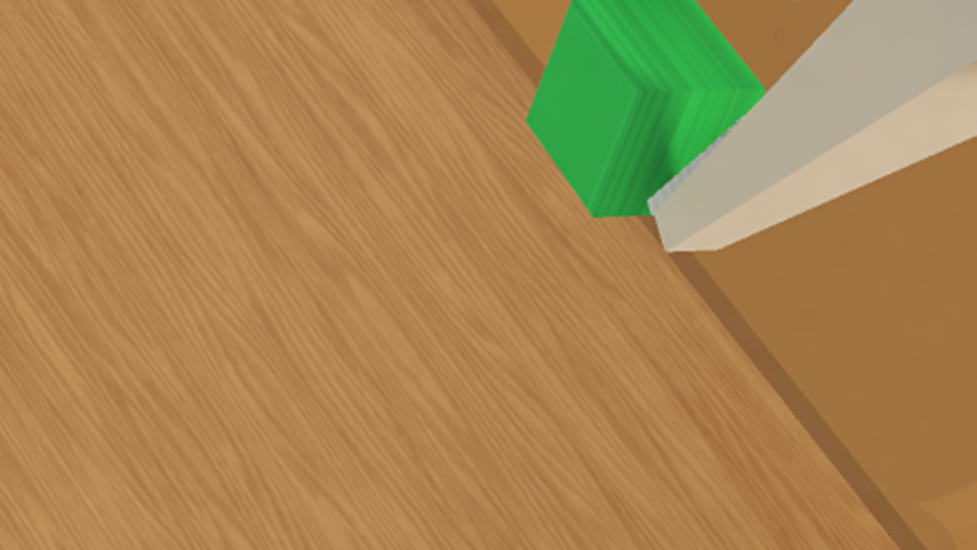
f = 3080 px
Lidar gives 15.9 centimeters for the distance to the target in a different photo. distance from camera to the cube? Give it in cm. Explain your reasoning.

Actual size ≈ 3.1 cm
Edge pixels: (557, 164), (702, 10)
Size in the image = √((702 − 557)² + (164 − 10)²) = 212 px
Distance from the camera = focal length × actual size / size in the image = 3080 × 3.1 / 212 = 45.0 cm
